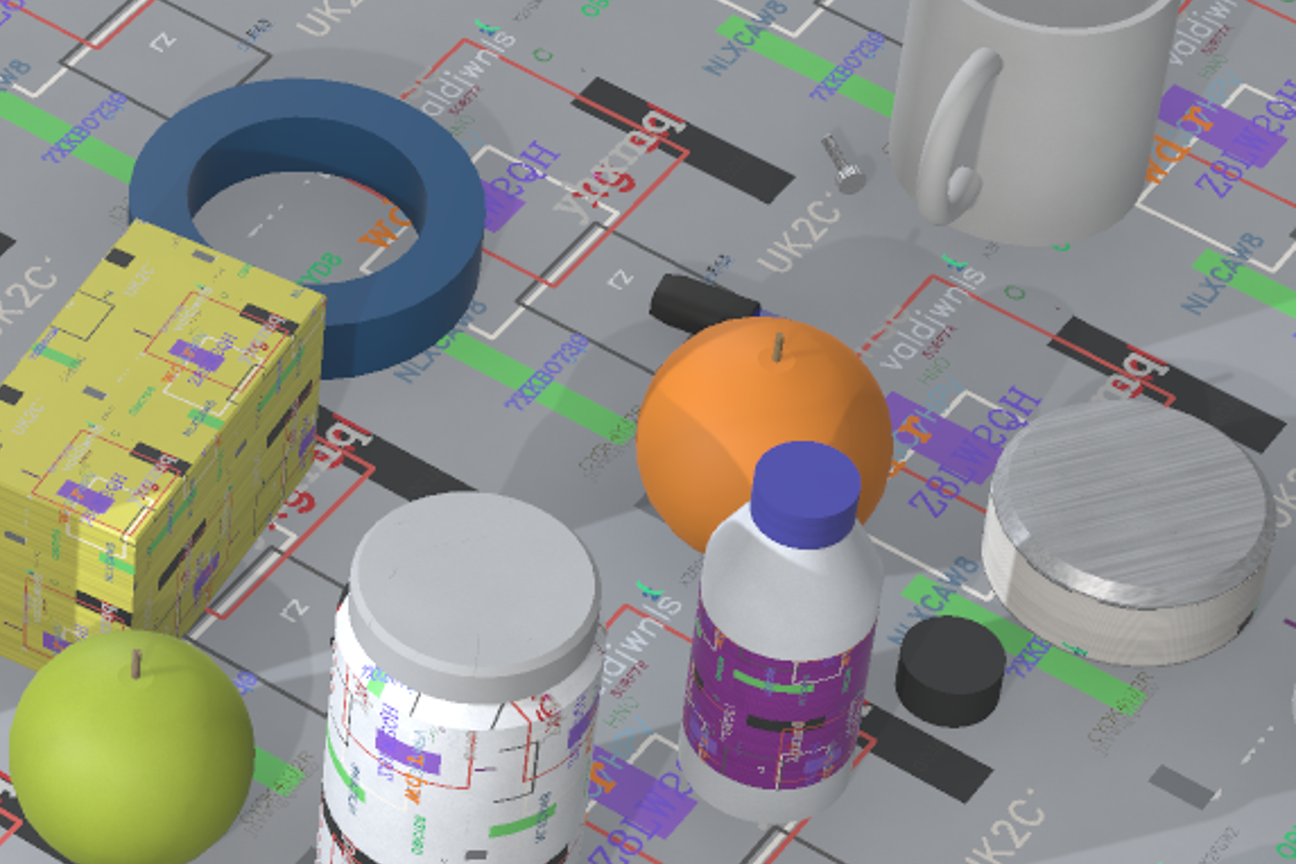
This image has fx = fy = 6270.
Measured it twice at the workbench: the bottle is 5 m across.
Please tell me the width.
I think there's been a mix-up: it looks like 5cm, not 5 m.
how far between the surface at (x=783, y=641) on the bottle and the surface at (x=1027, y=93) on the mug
around 26cm
